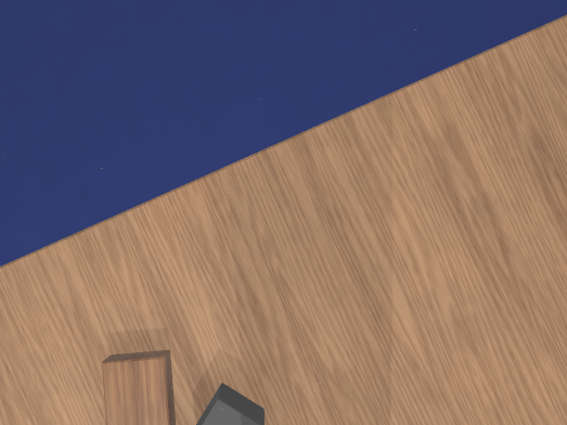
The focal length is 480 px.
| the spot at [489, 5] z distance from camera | 1.07m |
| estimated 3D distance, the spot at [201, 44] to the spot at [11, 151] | 0.466m |
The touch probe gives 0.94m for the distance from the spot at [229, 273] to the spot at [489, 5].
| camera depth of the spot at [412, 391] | 0.363m |
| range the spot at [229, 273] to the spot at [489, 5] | 0.94m |
